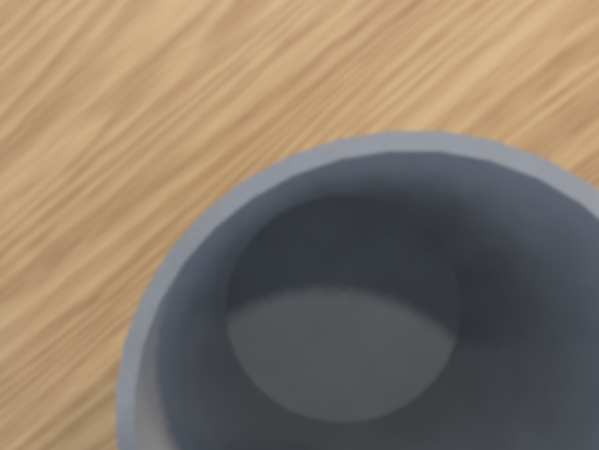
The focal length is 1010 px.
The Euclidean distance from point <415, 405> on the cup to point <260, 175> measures 4.5 in.
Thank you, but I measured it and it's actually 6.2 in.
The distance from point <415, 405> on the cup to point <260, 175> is 6.2 in.
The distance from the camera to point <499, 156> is 8.4 in.
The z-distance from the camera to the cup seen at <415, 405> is 13.5 in.
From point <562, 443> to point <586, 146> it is 4.6 in.
